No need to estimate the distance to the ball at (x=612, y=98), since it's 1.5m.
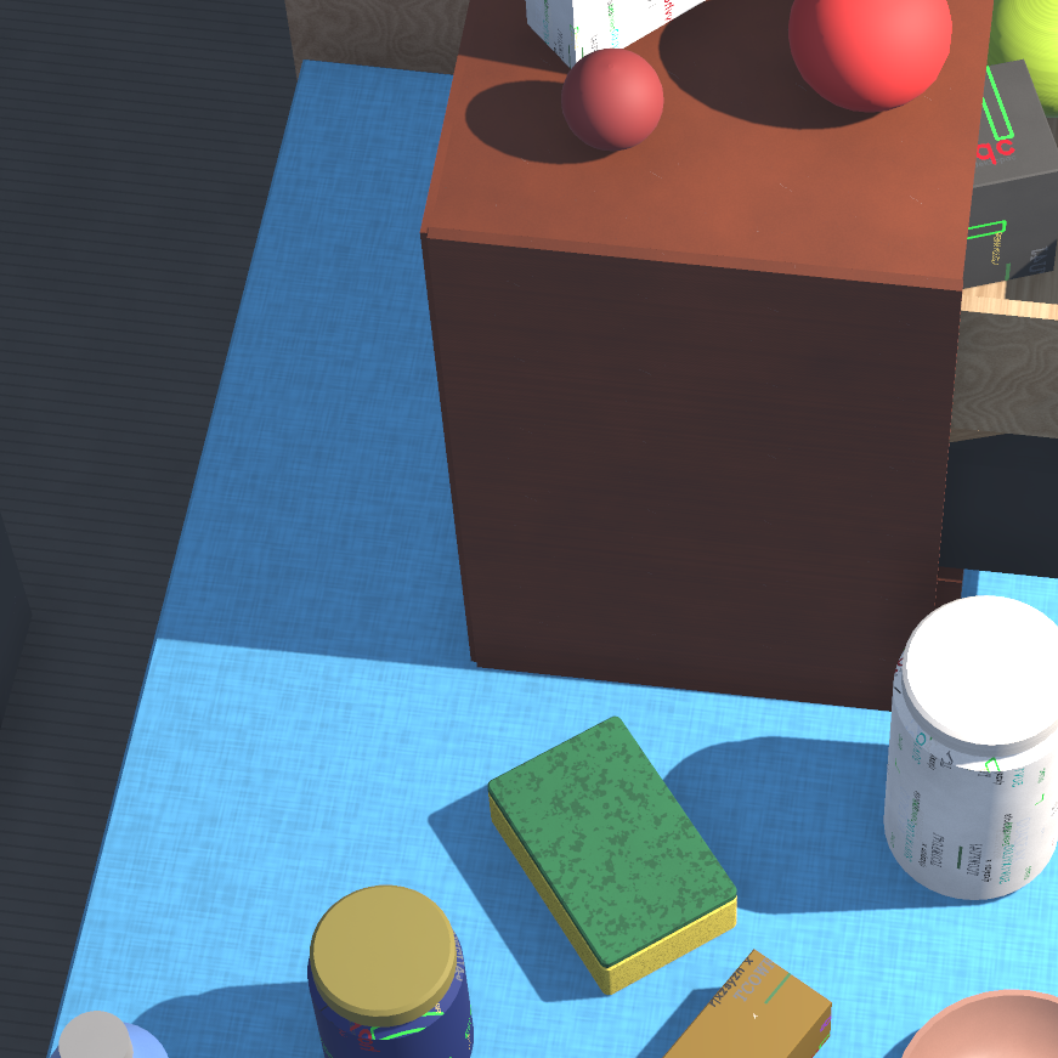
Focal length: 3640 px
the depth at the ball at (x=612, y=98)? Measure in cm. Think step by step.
Depth ≈ 150.0 cm (your figure)
So the depth is 150.0 cm.
